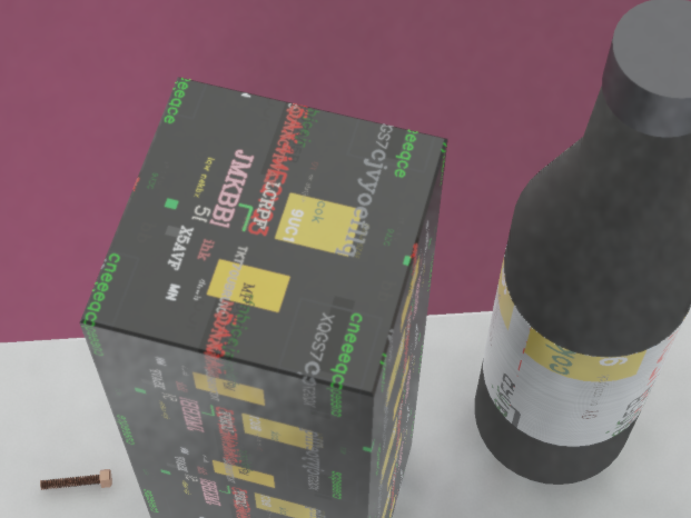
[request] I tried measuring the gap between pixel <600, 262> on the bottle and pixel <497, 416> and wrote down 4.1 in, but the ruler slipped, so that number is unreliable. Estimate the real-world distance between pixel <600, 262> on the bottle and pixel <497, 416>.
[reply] 4.9 in.
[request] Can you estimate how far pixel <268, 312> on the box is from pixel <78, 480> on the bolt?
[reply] 8.9 in.
